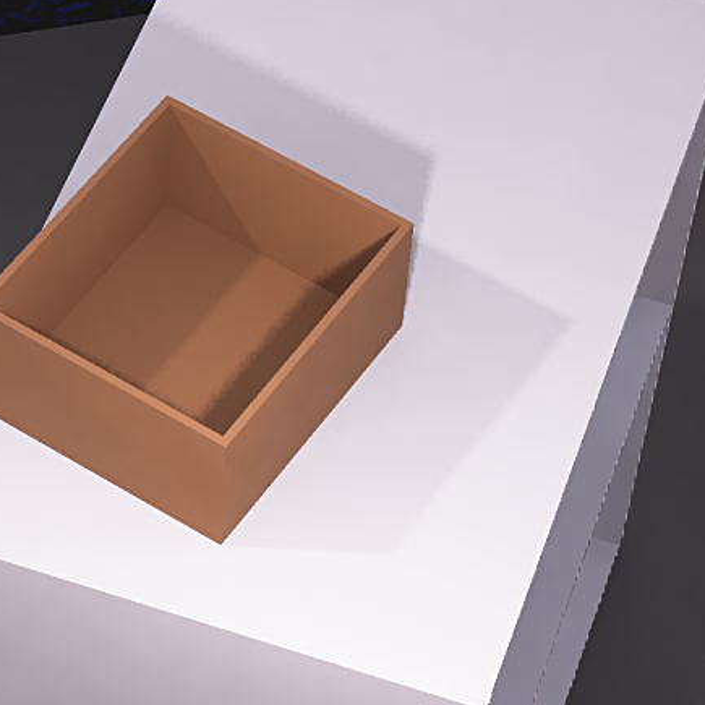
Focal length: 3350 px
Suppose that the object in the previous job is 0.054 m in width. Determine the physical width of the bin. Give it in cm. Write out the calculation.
Distance from the camera ≈ 172.1 cm
Endpoints: (44, 228), (341, 398)
Span in the image = √((341 - 44)² + (398 - 228)²) = 342 px
Actual span = distance from the camera · span in the image / focal length = 172.1 · 342 / 3350 = 17.6 cm
